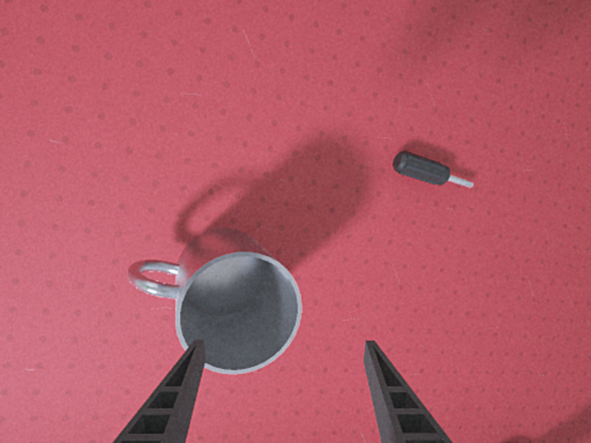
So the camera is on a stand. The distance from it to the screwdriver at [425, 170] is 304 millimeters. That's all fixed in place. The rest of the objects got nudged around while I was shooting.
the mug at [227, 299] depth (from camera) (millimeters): 287
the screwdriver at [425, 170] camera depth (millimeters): 304
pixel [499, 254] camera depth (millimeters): 359
